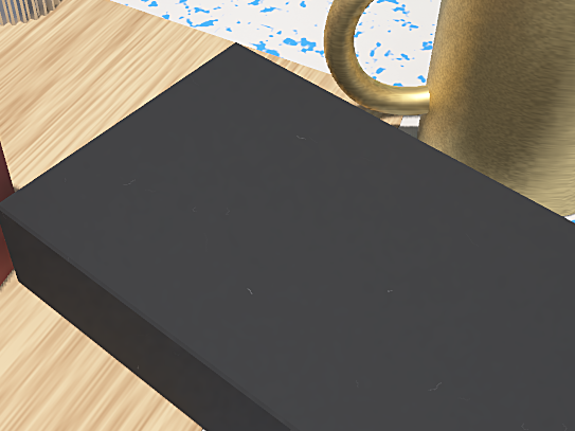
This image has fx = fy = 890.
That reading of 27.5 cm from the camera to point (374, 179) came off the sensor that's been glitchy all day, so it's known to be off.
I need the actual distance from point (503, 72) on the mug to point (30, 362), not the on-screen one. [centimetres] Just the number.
16.1
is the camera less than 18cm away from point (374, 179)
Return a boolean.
False
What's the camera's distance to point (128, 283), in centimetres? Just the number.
23.1
